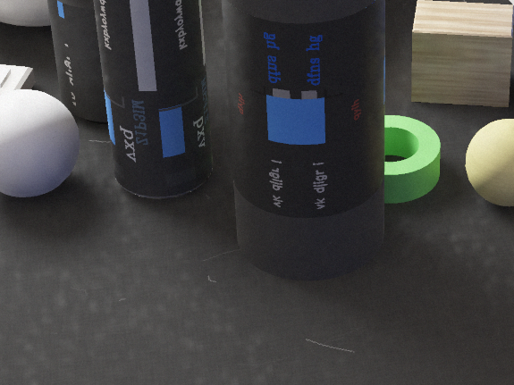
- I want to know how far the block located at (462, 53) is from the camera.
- 88.2 centimetres
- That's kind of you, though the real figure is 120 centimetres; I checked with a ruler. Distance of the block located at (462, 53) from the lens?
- 120 centimetres
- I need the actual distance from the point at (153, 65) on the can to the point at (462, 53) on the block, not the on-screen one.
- 26 centimetres
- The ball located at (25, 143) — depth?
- 107.8 centimetres
